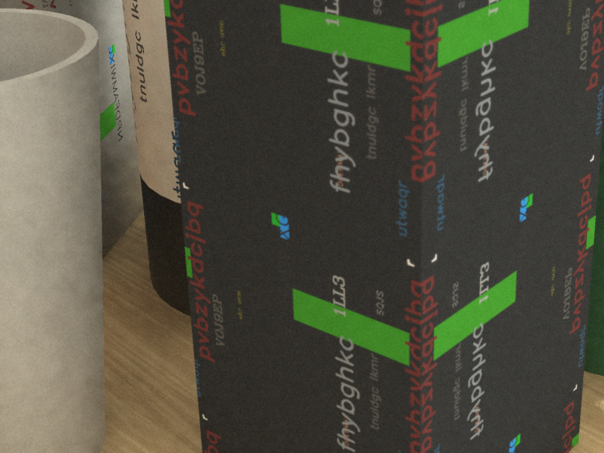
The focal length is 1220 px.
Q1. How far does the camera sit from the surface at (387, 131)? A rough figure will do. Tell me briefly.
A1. Roughly 0.23 metres from the viewpoint.

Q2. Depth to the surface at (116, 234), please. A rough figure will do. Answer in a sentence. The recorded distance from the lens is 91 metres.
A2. I think there's been a mix-up: it looks like 0.44 metres, not 91 metres.

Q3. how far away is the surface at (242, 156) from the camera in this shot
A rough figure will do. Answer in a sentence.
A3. That's 0.26 metres.

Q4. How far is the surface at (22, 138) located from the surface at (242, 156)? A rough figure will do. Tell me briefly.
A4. Around 0.05 metres.

